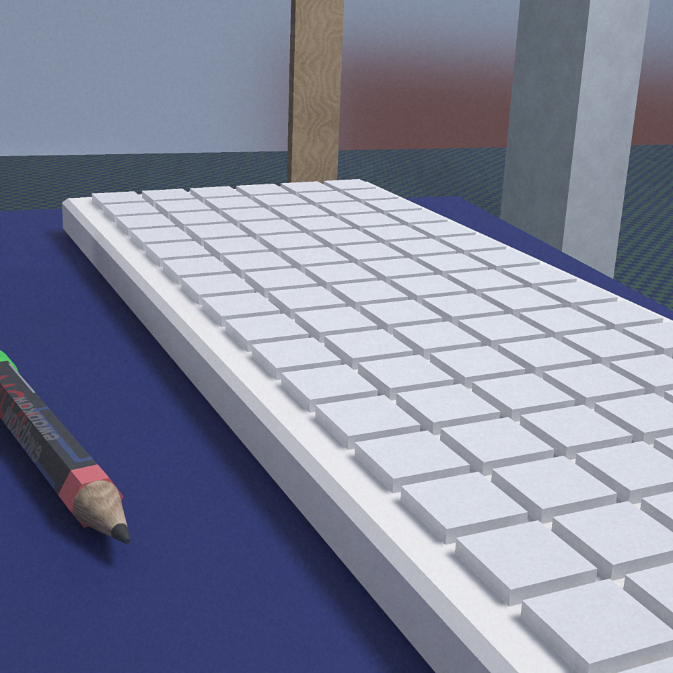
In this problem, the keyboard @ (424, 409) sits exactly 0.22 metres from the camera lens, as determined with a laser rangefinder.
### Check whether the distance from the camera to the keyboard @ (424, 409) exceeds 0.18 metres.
yes

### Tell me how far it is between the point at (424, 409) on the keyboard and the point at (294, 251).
0.12 metres

